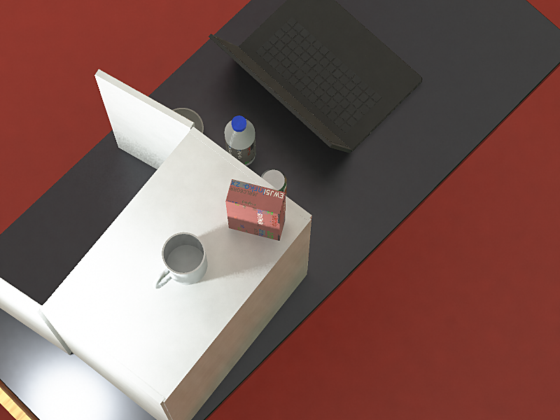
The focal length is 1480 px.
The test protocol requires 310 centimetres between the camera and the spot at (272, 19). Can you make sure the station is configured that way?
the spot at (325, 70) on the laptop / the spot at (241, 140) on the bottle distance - 30 centimetres
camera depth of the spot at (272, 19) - 318 centimetres
